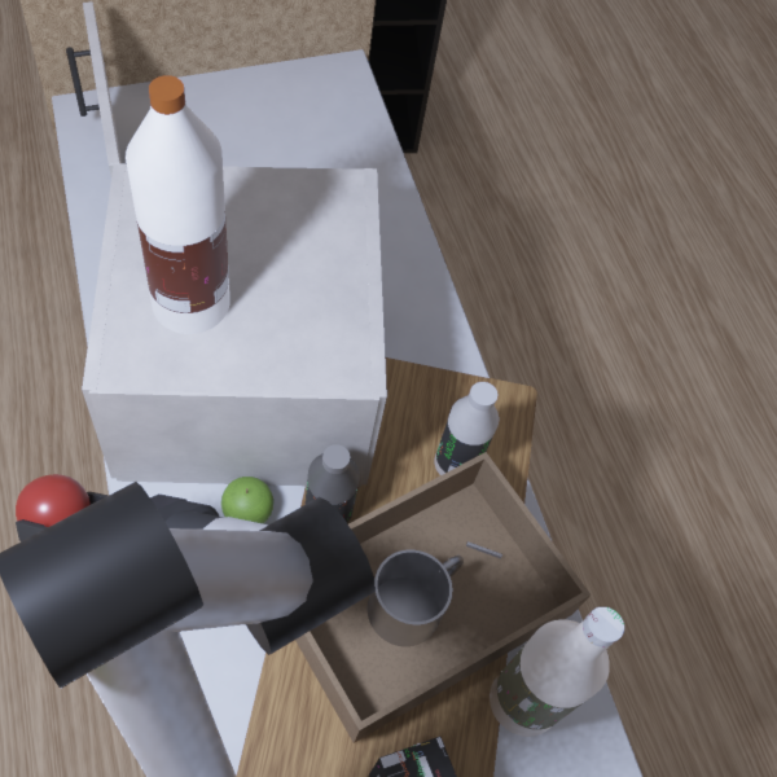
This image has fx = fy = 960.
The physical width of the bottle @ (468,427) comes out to 54mm.
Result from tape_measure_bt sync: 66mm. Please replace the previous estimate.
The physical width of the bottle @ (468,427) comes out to 66mm.
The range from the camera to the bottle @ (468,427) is 1342mm.
